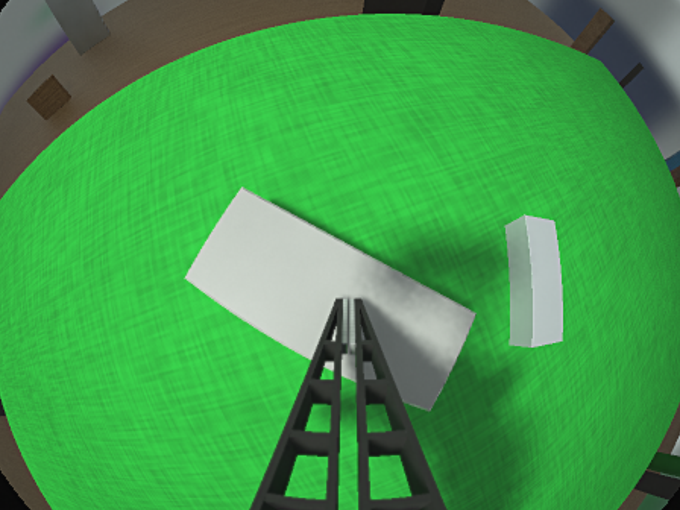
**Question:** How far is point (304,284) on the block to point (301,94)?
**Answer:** roughly 5.6in

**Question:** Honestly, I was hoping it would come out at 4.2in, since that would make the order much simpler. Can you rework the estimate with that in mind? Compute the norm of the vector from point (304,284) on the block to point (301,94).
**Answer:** Just about 5.6in.

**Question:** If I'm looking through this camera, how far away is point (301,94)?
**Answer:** Approximately 6.4in.

